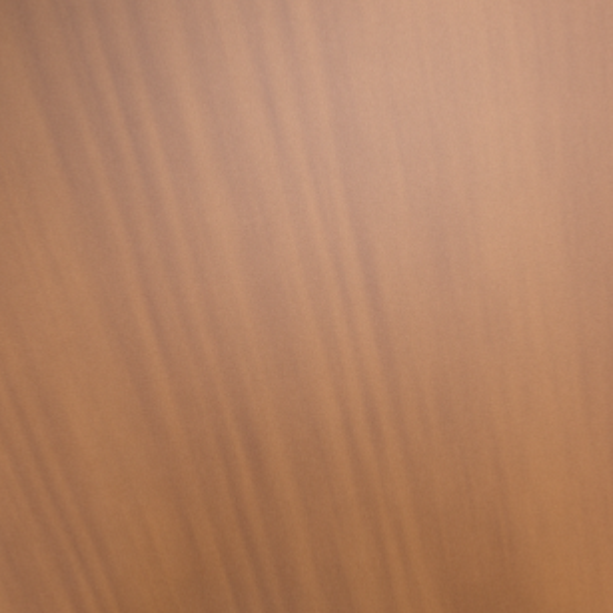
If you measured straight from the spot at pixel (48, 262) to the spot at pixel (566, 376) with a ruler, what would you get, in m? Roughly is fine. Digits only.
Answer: 0.05
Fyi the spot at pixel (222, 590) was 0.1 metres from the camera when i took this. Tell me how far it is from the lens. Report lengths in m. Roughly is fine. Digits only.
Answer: 0.1
